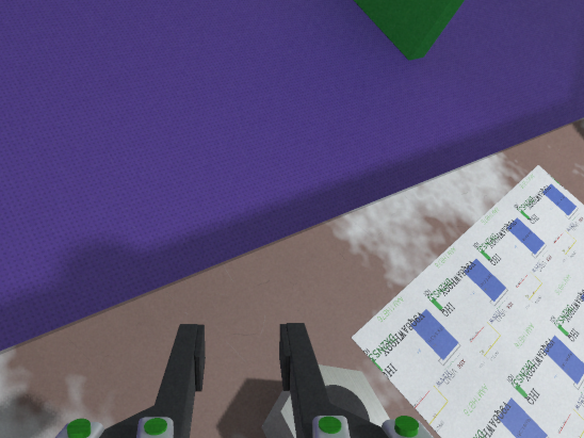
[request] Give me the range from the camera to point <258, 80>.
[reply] 1461 millimeters.
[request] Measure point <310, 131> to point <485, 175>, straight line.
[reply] 1089 millimeters.
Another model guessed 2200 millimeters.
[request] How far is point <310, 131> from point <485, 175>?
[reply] 1089 millimeters.
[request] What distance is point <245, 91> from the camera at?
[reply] 1418 millimeters.
